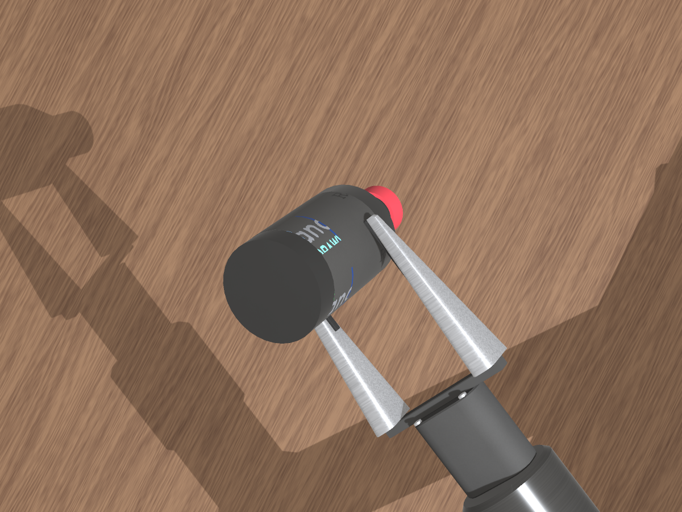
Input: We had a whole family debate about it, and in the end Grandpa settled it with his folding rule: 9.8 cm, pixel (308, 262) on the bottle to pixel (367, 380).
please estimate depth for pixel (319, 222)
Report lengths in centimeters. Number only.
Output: 58.6
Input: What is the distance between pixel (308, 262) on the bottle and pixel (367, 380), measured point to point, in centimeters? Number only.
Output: 9.8
